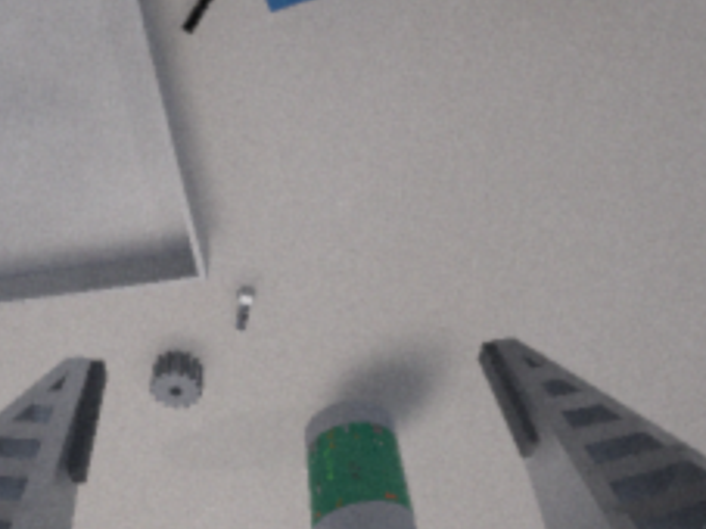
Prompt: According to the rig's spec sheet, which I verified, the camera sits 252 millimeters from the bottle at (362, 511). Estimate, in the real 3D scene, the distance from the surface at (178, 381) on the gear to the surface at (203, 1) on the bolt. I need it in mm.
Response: 164 millimeters

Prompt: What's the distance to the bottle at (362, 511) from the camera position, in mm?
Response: 252 millimeters

